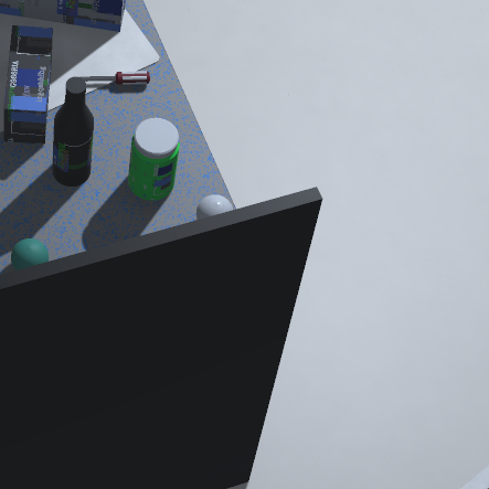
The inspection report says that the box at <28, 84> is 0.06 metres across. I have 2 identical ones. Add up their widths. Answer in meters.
0.12 metres
